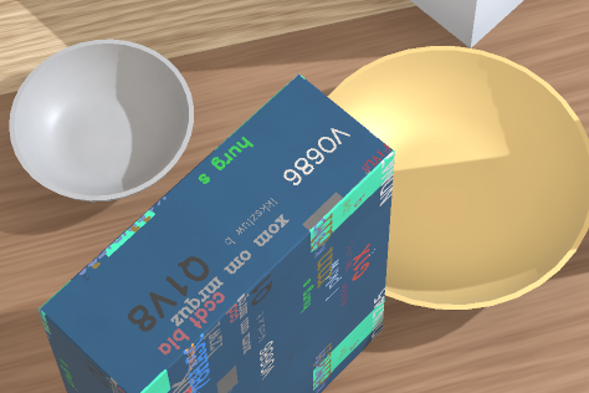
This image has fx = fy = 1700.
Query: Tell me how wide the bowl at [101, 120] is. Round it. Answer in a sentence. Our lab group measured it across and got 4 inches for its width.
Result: You said it's 4 inches.
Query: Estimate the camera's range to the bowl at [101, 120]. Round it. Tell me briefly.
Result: 38 inches from the camera.
